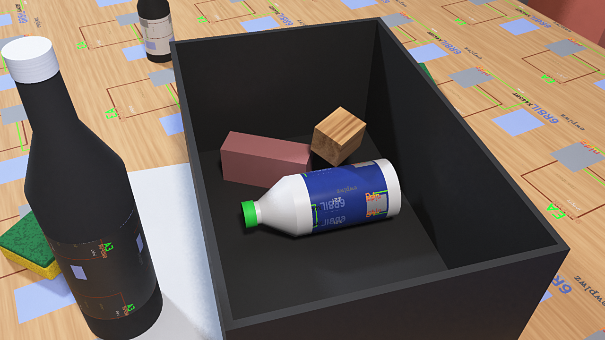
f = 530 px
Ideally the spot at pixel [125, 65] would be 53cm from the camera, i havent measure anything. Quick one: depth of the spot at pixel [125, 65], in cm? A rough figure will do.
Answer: 88cm.
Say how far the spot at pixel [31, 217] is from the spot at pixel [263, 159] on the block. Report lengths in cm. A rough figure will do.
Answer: 27cm.
